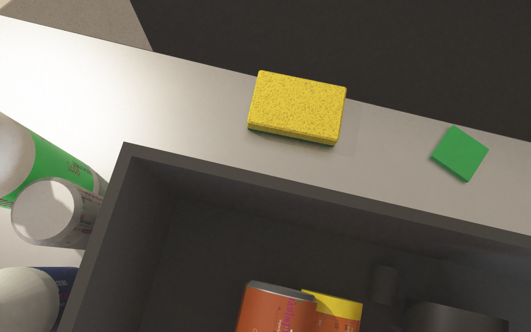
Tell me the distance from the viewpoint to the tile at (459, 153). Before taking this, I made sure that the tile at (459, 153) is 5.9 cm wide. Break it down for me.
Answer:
Real size ≈ 5.9 cm (as stated)
Endpoints: (441, 141), (478, 166)
Size in the image = √((478 − 441)² + (166 − 141)²) = 45 px
Focal length ≈ 370 px
Depth = focal length × real size / size in the image = 370 × 5.9 / 45 = 48.5 cm
